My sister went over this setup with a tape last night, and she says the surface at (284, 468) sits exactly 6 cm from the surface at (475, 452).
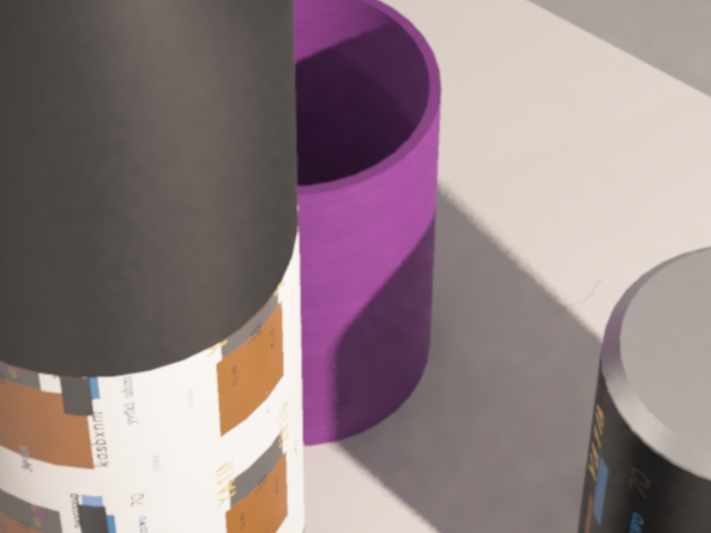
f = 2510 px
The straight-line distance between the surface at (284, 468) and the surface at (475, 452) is 6 cm.
